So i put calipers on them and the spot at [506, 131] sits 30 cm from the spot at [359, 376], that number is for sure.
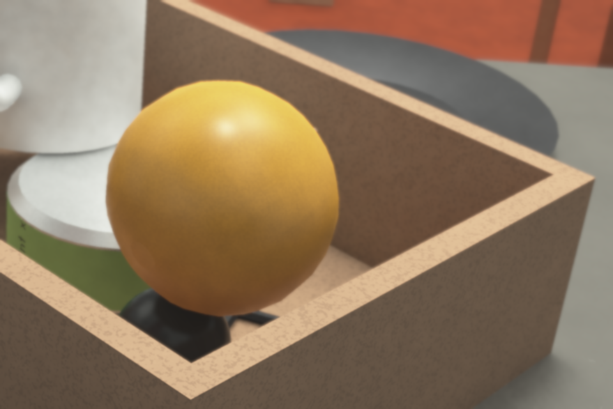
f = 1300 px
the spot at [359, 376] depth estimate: 39 cm
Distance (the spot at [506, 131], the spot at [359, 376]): 30 cm
